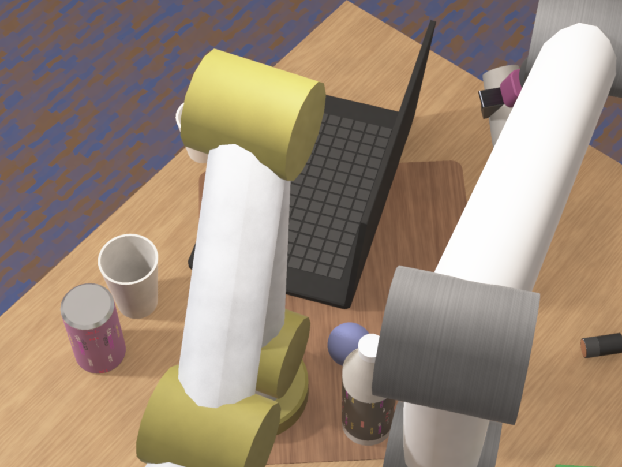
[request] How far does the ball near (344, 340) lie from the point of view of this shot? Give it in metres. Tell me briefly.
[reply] Depth: 1.7 m.
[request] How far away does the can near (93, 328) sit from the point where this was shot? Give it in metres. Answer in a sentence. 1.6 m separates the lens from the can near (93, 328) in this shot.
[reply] It's 1.6 m, as stated.
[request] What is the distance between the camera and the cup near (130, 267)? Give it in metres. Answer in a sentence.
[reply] The camera is 1.7 m from the cup near (130, 267).
